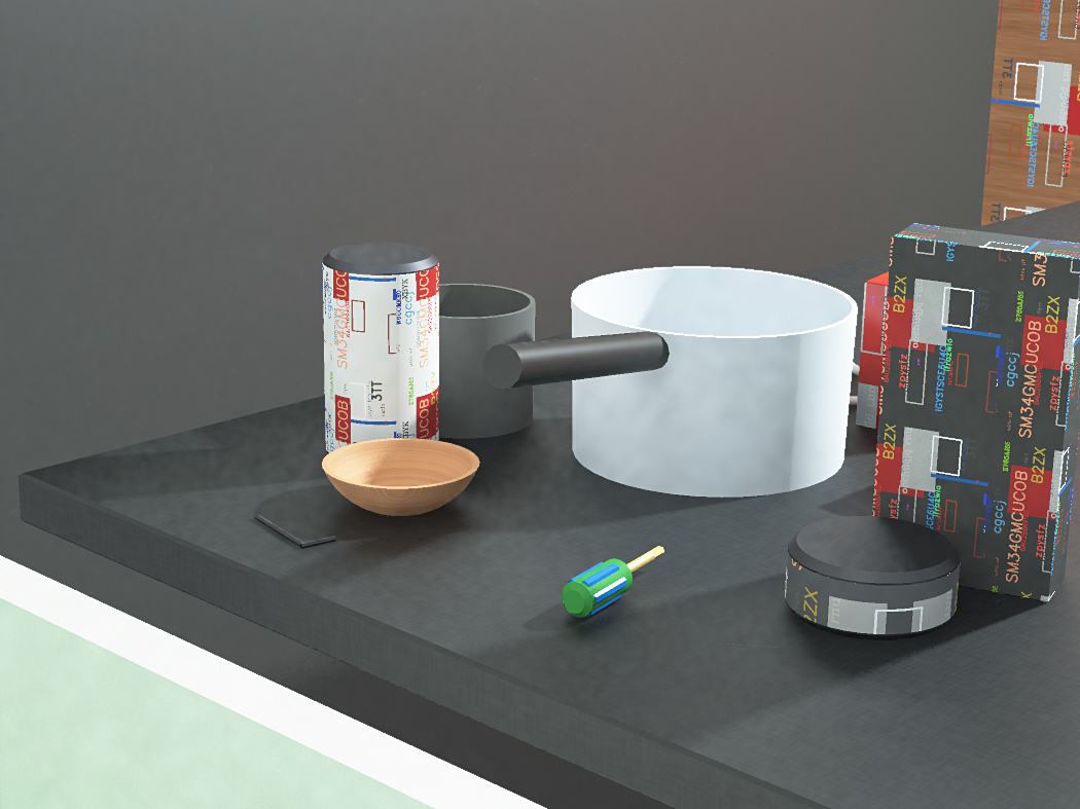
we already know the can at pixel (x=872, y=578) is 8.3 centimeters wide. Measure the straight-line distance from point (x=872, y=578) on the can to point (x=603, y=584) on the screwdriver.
13.2 centimeters
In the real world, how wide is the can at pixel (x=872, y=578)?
8.3 centimeters
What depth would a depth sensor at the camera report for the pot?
113.4 centimeters
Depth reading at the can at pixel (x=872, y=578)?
96 centimeters
